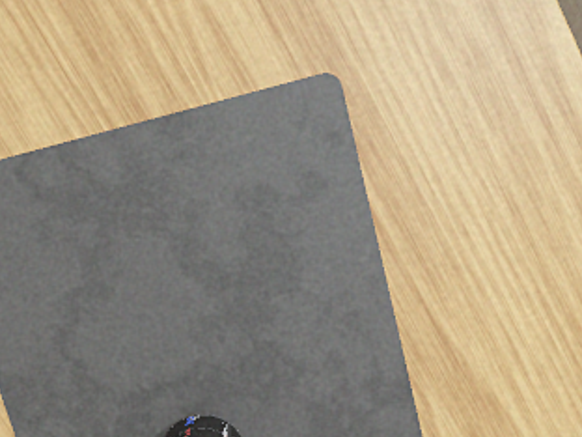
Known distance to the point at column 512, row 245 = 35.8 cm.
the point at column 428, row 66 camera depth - 34.3 cm.
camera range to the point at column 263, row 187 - 33.9 cm.
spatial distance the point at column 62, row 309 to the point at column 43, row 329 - 1.7 cm.
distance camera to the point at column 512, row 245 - 35.8 cm.
